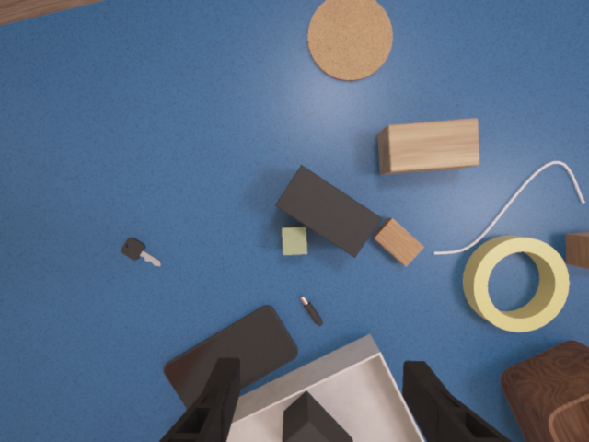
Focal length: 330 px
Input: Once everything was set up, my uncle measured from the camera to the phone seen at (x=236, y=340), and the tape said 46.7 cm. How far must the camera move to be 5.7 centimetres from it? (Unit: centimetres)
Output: That would be 41 centimetres.
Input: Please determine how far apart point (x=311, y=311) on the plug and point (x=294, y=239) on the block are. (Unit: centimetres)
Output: 11.4 centimetres
